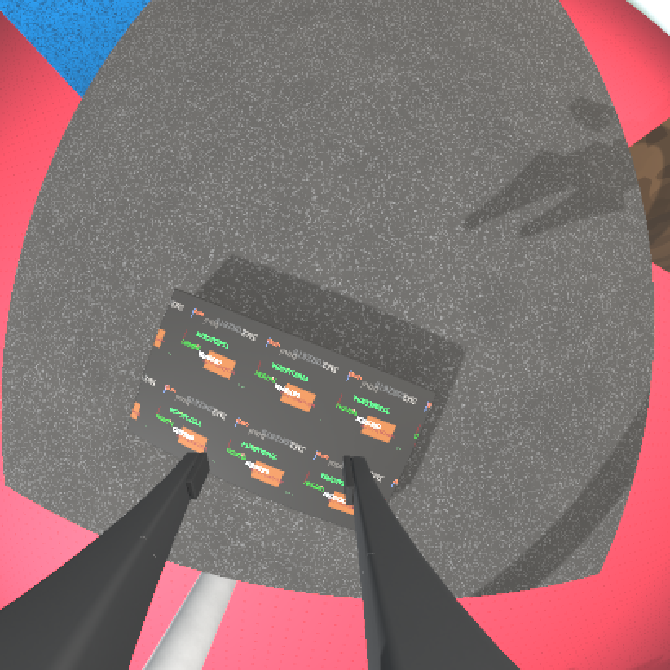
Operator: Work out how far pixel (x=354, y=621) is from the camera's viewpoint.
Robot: about 0.795 meters
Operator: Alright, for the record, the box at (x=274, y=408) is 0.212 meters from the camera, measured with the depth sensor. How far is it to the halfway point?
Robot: 0.106 meters
